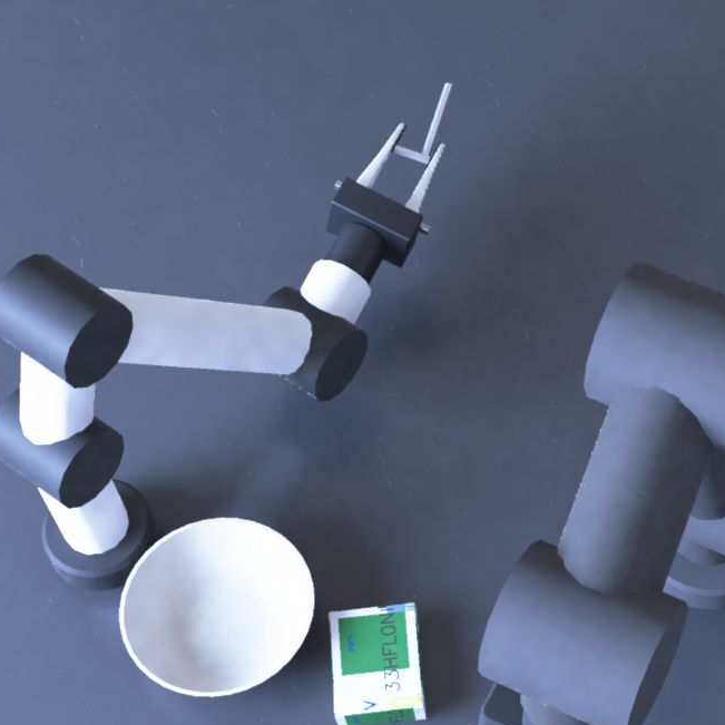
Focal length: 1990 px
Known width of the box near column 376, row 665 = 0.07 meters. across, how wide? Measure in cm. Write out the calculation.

Physical size ~ 7.0 cm (as stated)
So the width is 7.0 cm.
